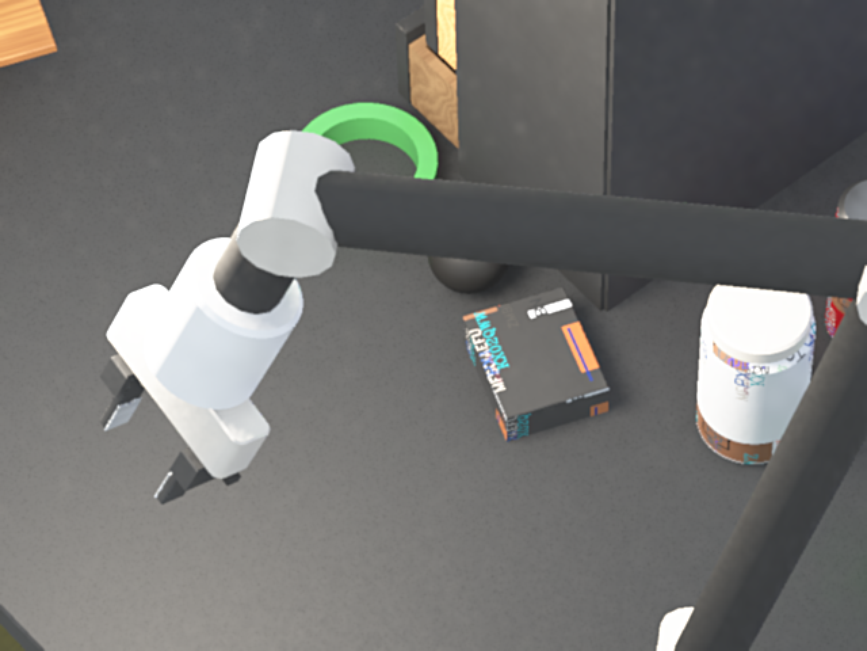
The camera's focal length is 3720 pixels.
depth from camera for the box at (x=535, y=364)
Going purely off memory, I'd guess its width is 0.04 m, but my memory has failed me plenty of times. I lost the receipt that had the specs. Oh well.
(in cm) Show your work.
Actual size: about 7.5 cm
Endpoints: (484, 385), (586, 342)
Size in the image = sqrt((586 - 484)^2 + (385 - 342)^2) = 111 px
Distance from the camera = focal length * actual size / size in the image = 3720 * 7.5 / 111 = 251.4 cm
